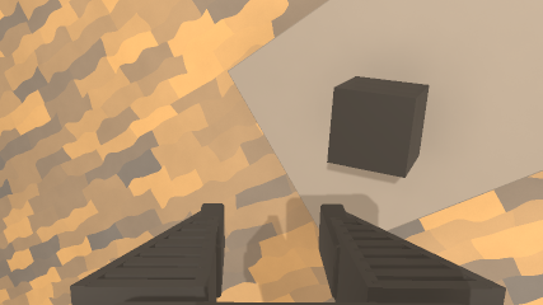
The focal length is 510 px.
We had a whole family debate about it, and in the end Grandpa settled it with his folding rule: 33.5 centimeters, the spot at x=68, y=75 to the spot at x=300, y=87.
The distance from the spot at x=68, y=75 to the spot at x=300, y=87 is 33.5 centimeters.
